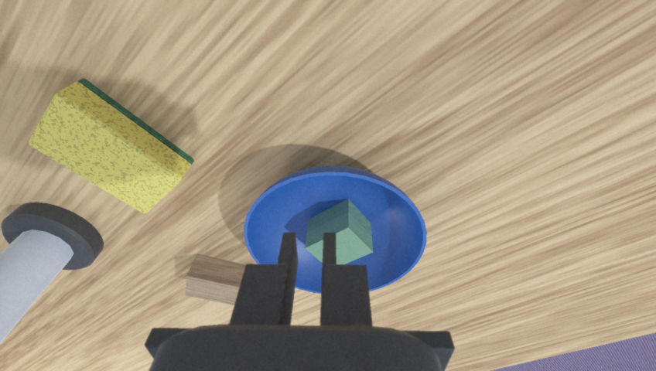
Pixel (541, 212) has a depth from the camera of 298 millimeters.
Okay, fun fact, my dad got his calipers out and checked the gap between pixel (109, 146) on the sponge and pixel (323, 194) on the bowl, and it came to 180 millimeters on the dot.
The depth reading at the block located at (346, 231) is 275 millimeters.
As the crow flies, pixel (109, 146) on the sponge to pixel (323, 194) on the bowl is 180 millimeters.
